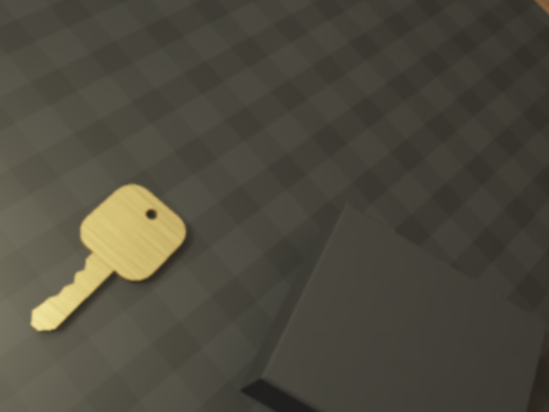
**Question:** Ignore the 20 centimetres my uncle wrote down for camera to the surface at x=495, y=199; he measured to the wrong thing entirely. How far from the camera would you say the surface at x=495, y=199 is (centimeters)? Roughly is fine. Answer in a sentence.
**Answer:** The camera is 24 centimetres from the surface at x=495, y=199.

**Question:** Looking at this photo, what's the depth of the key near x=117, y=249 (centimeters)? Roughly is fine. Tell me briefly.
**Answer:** Depth: 18 centimetres.

